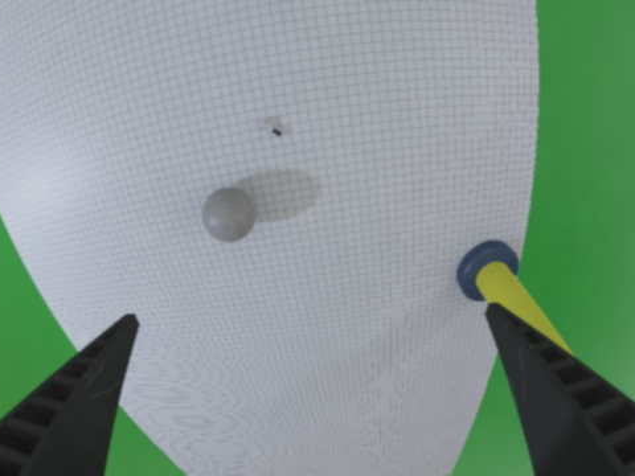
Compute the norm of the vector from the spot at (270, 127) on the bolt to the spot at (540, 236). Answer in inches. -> 49.6 in
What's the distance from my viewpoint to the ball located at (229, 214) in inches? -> 12.7 in
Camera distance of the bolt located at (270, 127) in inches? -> 12.9 in
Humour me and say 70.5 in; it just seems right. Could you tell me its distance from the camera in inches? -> 12.9 in
